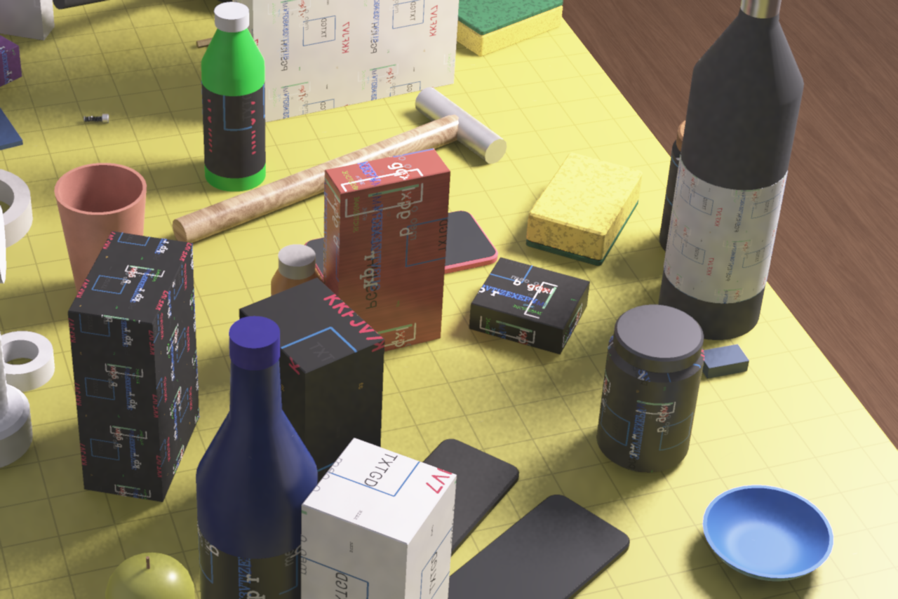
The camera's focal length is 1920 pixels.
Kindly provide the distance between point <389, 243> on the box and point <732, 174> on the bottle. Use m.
0.28 m.
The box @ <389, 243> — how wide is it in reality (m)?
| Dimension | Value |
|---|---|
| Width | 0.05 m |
0.05 m.
